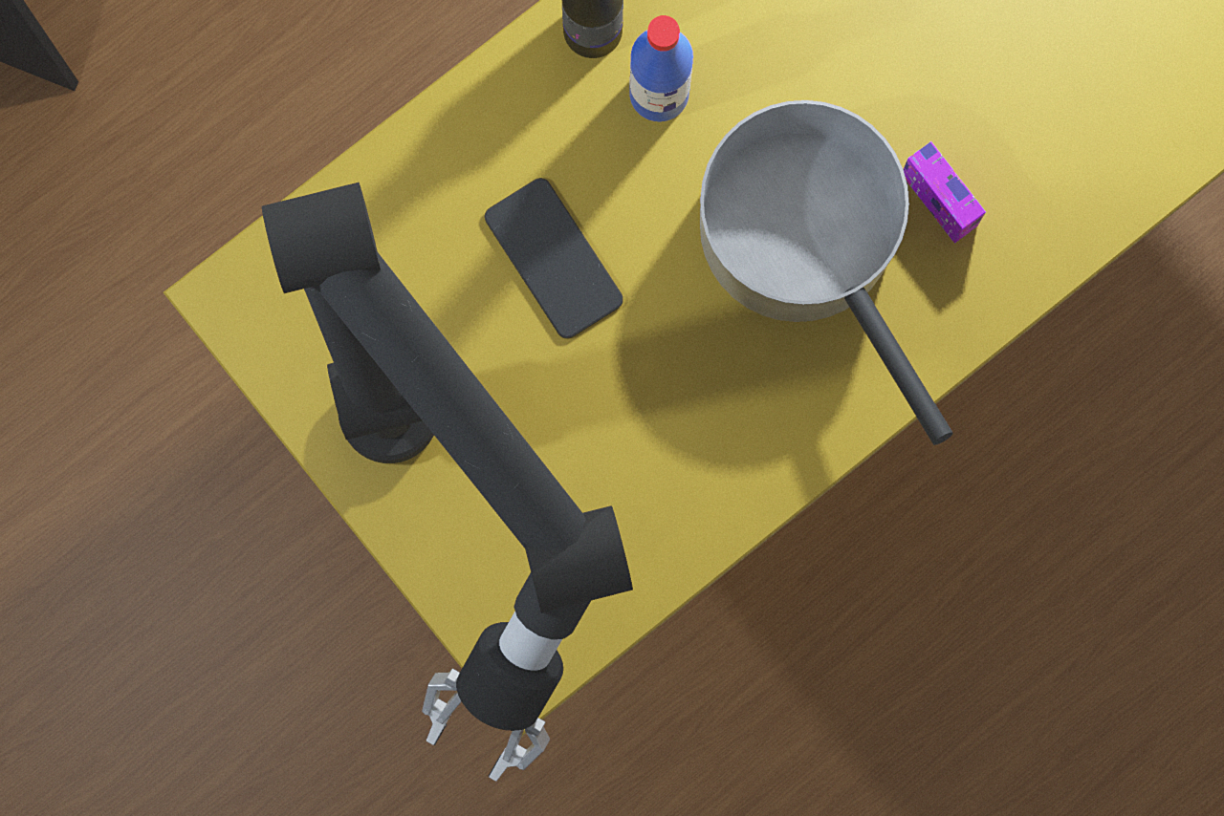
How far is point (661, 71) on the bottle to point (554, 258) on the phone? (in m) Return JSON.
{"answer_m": 0.24}
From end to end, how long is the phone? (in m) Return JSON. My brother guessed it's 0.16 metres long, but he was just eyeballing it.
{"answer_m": 0.15}
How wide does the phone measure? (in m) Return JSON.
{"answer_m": 0.07}
